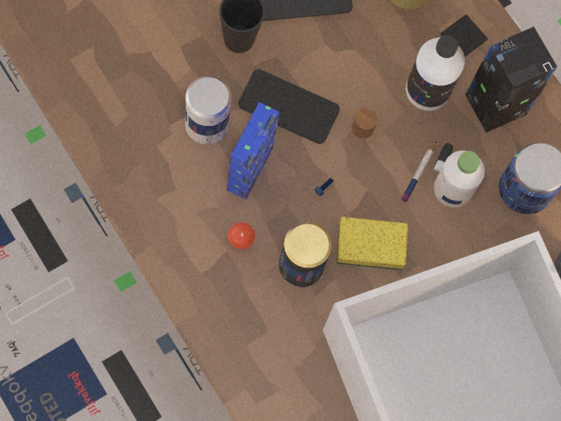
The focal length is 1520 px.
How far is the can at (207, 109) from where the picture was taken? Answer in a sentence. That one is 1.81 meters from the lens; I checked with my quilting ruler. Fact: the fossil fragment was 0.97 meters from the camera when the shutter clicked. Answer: I'll go with the given 1.81 meters.
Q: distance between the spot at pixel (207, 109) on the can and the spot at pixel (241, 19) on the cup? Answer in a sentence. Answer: It comes to 0.18 meters.
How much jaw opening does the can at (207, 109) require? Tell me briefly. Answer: 0.05 meters
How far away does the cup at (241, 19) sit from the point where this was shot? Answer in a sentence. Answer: That's 1.94 meters.
